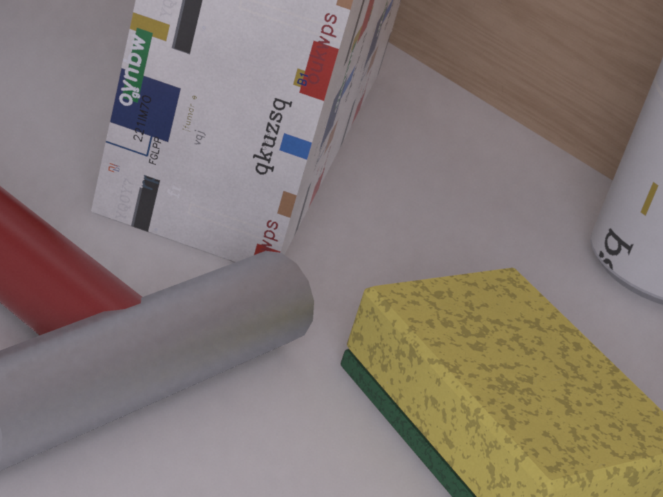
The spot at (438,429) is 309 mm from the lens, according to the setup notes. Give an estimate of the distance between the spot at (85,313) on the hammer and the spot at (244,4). 74 mm.
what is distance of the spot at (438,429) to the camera 309 mm.
